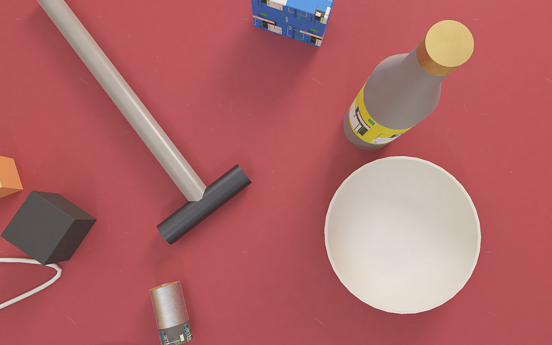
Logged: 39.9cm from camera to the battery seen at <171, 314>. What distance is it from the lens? 39.9cm
